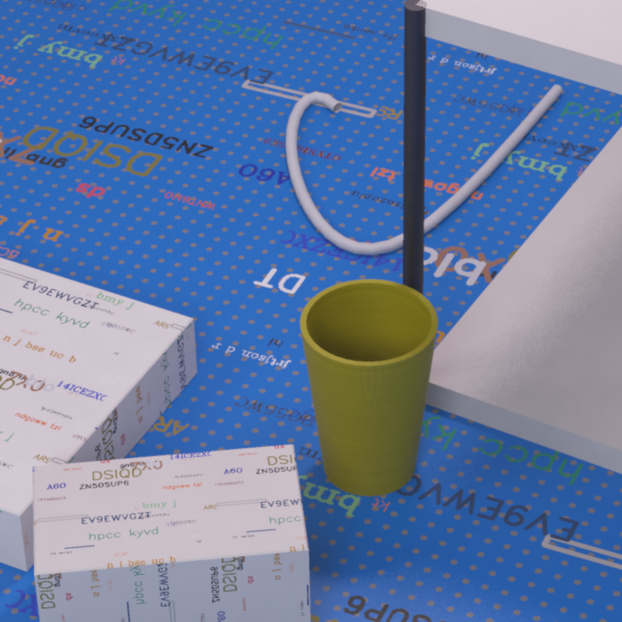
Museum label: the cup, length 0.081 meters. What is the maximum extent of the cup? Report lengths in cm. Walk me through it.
Physical size = 8.1 cm (your figure)
There's nothing to calculate: the length is 8.1 cm.
